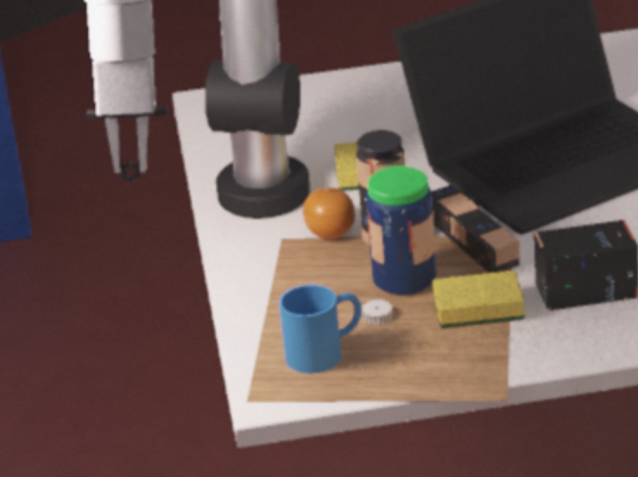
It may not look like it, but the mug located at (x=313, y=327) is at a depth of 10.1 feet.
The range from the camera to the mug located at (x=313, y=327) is 10.1 feet.
